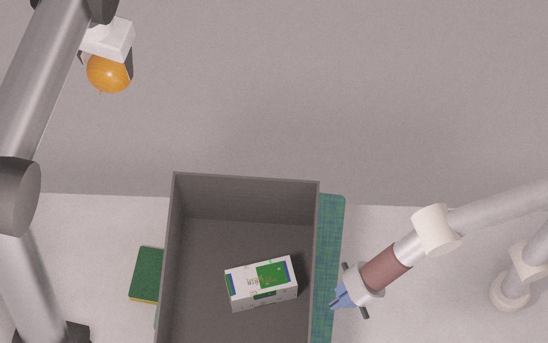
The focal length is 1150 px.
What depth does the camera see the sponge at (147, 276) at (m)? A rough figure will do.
2.1 m
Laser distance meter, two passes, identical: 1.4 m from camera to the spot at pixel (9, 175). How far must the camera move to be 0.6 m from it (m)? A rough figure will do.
0.8 m
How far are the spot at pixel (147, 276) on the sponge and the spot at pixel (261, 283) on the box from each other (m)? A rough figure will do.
0.2 m
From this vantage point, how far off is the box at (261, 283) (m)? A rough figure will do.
2.1 m
